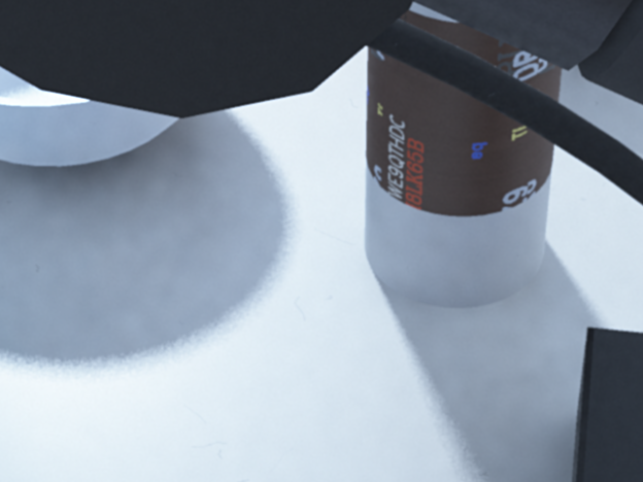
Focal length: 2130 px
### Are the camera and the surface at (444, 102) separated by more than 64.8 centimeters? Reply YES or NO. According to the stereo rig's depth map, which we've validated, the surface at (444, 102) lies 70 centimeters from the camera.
YES

